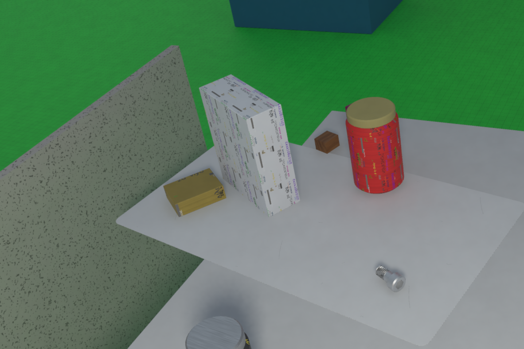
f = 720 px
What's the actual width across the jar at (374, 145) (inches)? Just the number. 3.2
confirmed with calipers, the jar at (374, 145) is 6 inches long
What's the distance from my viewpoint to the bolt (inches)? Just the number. 37.8
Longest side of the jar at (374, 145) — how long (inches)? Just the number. 6
